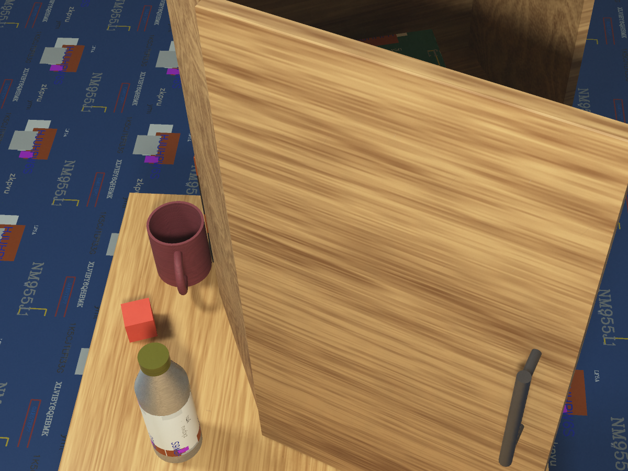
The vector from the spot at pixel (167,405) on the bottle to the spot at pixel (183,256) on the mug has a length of 23.7cm.
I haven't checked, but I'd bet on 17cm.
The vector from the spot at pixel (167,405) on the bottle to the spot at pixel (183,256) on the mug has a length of 23.7cm.
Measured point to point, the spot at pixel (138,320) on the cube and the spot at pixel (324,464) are 26.8cm apart.
